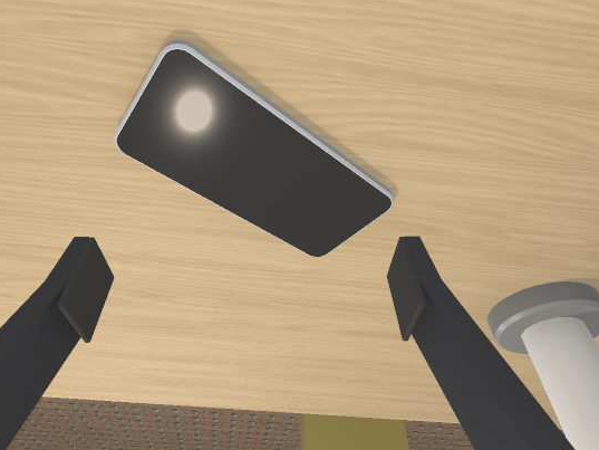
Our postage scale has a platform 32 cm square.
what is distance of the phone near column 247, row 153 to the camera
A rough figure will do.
Maybe 21 cm.

